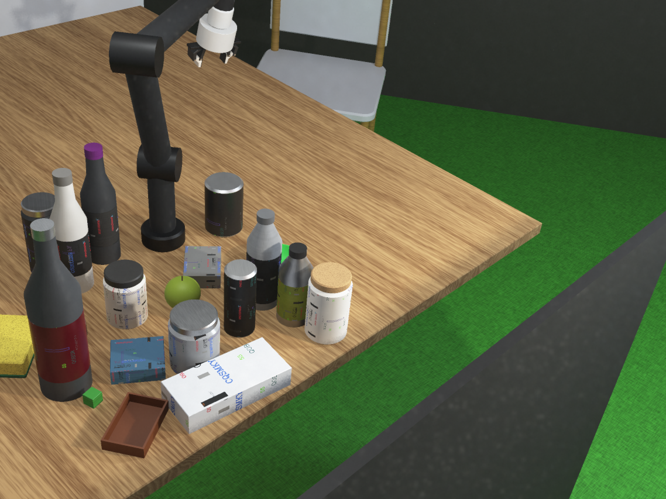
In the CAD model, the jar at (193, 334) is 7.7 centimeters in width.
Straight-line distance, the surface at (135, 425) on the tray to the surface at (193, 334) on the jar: 15.7 centimeters.
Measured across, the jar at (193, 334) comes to 7.7 centimeters.
